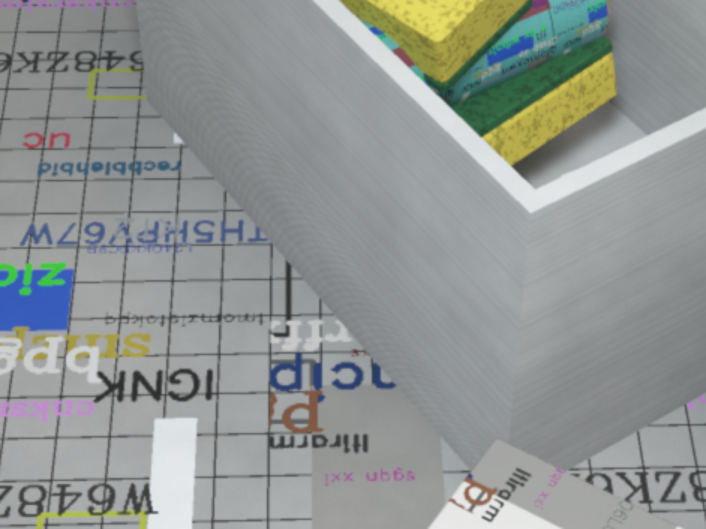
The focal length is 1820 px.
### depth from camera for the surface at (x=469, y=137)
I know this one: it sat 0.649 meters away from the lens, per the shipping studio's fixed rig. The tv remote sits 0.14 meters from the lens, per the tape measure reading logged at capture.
0.649 meters

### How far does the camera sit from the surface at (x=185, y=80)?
~0.86 meters

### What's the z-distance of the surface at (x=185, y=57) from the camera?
~0.848 meters

